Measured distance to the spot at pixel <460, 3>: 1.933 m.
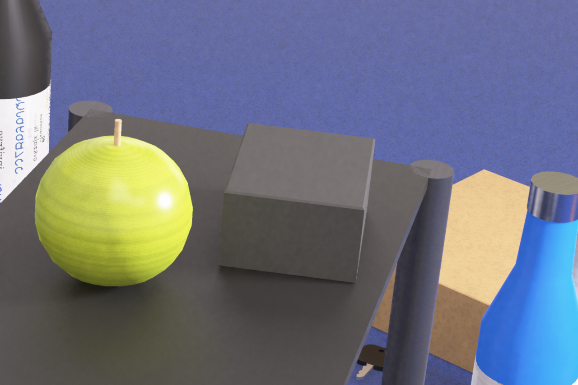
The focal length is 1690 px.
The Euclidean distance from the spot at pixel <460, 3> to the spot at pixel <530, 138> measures 0.385 m.
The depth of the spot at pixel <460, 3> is 1.933 m.
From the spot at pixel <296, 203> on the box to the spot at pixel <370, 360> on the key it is 0.541 m.
